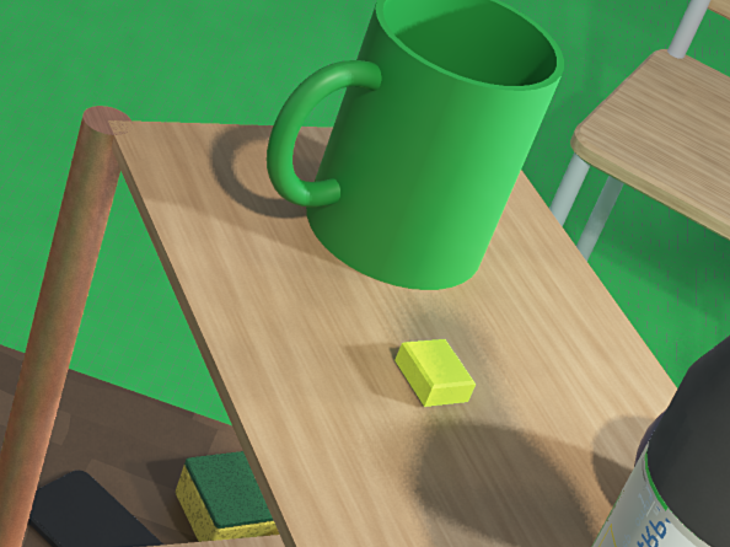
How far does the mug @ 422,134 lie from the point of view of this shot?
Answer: 631 millimeters
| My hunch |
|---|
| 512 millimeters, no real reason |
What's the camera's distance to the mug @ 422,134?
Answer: 631 millimeters
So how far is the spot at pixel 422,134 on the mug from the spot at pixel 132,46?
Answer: 2517 millimeters
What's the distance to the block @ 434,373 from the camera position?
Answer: 617 millimeters
